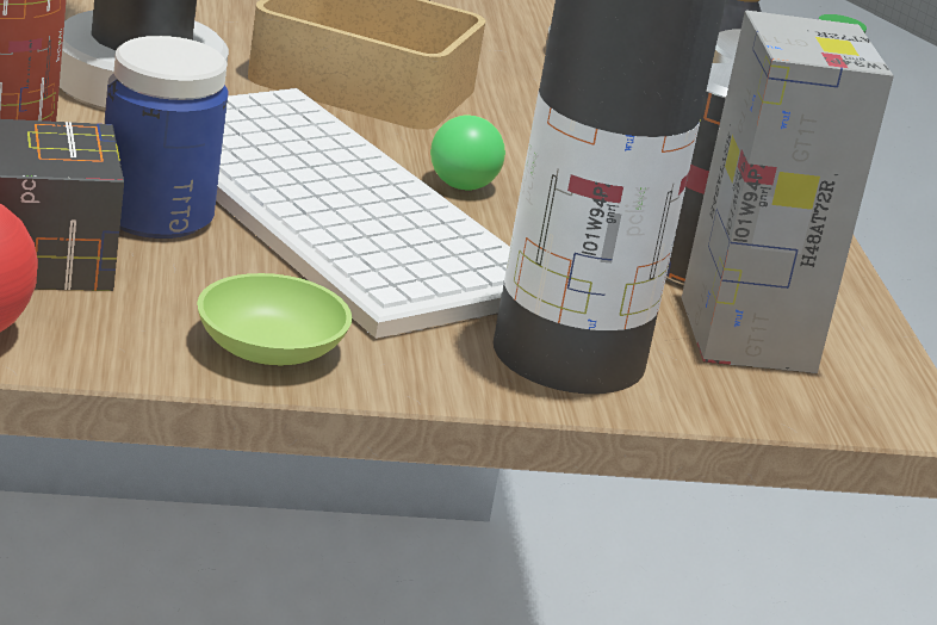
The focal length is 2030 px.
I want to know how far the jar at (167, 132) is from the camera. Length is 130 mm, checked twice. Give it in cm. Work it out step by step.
Actual size = 13.0 cm (given)
Endpoints: (153, 238), (173, 37)
Size in the image = sqrt((173 - 153)**2 + (238 - 37)**2) = 202 px
Distance from the camera = focal length * actual size / size in the image = 2030 * 13.0 / 202 = 130.6 cm
